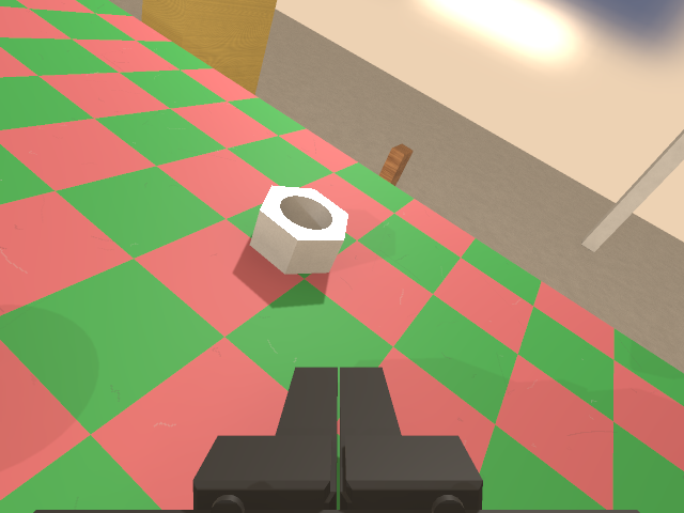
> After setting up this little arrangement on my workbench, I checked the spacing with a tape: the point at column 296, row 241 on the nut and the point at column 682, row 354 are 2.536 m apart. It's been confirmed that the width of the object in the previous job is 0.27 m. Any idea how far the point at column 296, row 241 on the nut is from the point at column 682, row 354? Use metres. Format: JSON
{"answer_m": 2.536}
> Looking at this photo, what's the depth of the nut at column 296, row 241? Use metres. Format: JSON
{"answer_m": 0.158}
